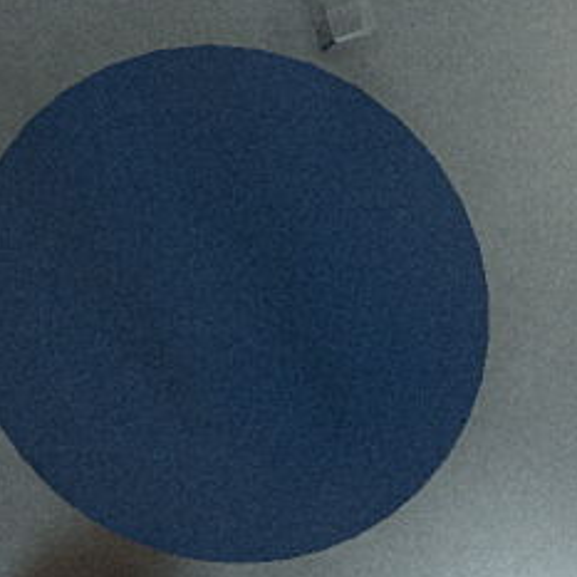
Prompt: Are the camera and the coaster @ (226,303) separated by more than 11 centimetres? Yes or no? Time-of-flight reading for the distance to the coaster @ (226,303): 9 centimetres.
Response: no

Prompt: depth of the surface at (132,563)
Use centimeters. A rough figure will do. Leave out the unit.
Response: 10

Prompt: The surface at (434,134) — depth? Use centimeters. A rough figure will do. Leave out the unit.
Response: 9

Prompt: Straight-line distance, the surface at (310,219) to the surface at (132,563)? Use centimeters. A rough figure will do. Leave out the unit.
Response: 6

